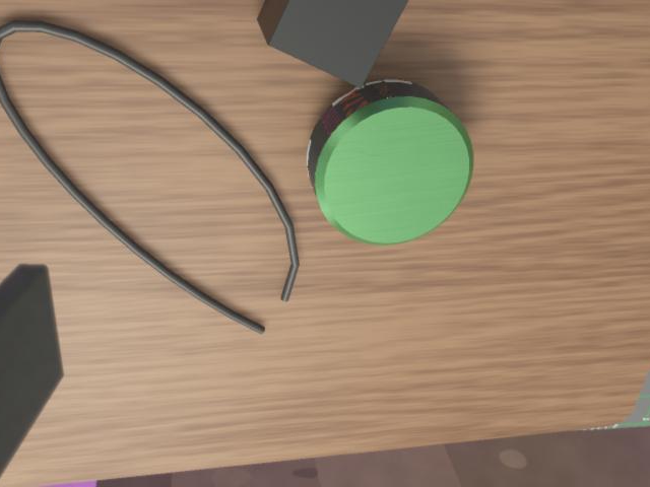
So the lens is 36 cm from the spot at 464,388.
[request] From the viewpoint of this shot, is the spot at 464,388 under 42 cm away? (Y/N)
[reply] Y
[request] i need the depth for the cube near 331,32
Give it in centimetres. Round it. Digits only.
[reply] 22
